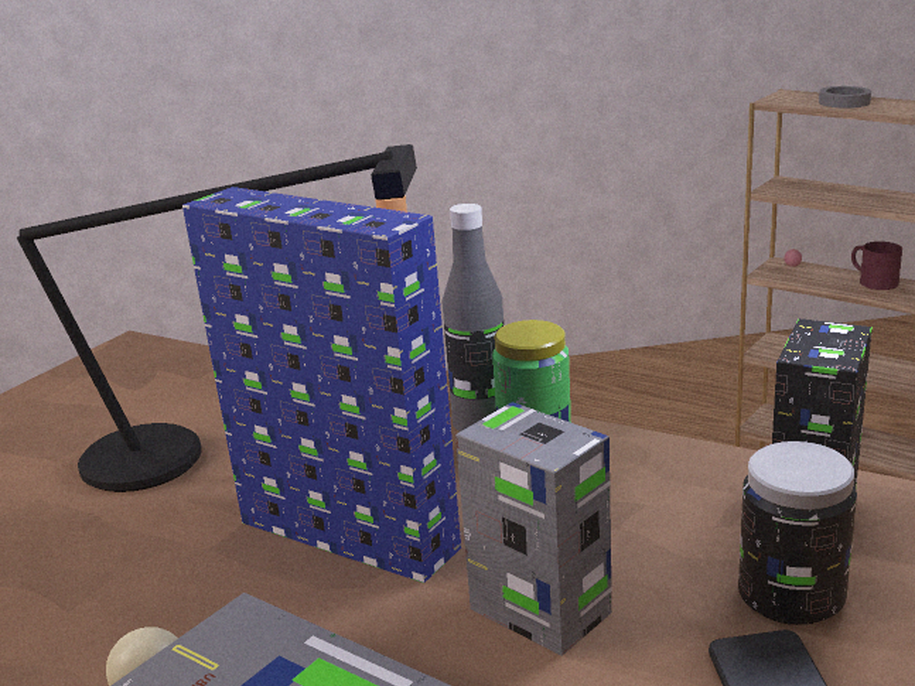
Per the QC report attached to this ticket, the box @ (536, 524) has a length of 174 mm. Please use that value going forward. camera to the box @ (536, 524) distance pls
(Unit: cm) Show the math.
Actual size ≈ 17.4 cm (as stated)
Edges: (531, 409), (537, 642)
Size in pixels = √((537 − 531)² + (642 − 409)²) = 233 px
Focal length ≈ 1070 px
Distance from the camera = focal length × actual size ÷ size in pixels = 1070 × 17.4 ÷ 233 = 79.9 cm
